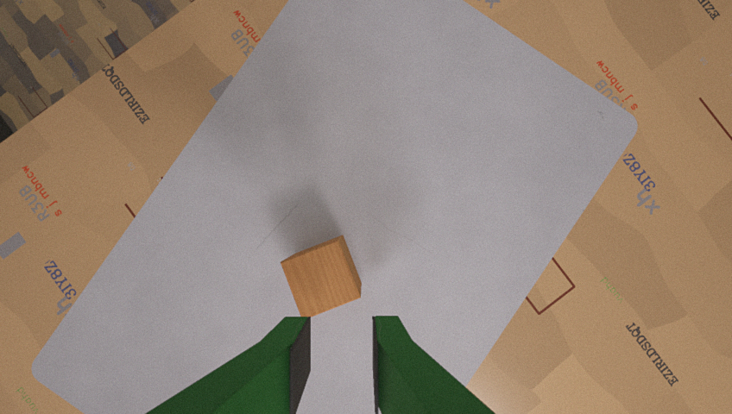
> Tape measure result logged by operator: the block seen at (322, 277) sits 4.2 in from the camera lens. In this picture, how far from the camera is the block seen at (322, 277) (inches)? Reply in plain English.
The camera sees the block seen at (322, 277) at a depth of 4.2 in.
